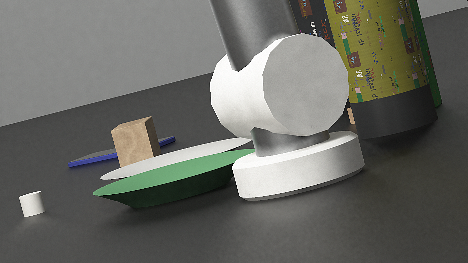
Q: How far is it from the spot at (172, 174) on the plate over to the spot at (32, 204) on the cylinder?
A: roughly 0.19 metres
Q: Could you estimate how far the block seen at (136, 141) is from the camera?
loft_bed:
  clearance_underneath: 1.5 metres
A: roughly 1.9 metres
